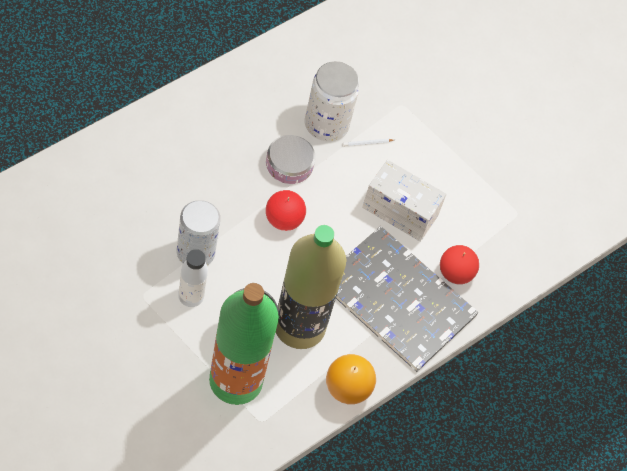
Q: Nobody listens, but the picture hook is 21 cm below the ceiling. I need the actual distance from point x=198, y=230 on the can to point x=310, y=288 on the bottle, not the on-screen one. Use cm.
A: 24 cm
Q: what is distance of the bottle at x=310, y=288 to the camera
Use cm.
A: 244 cm
